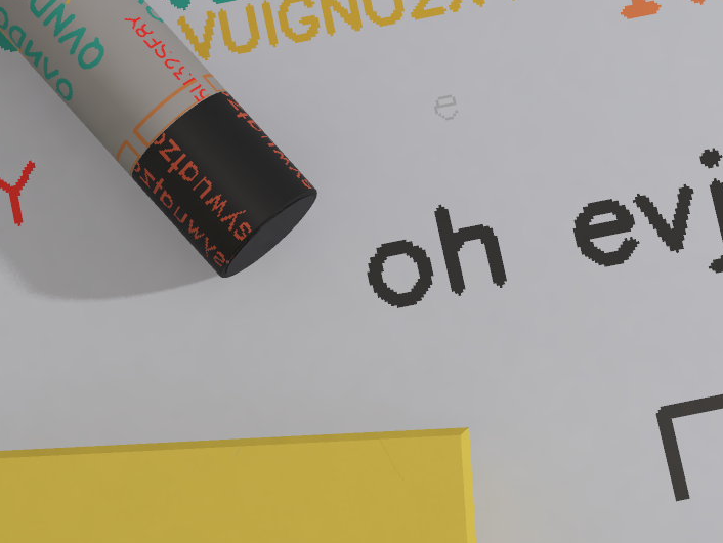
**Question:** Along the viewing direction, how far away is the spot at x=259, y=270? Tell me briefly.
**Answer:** I'd estimate 54.9 cm.

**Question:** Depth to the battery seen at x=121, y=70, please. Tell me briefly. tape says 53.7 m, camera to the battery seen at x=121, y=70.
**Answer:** Roughly 53.7 cm. The 53.7 m figure must have the wrong number or unit.

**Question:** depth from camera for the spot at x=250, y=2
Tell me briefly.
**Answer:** It's about 55.9 cm away.

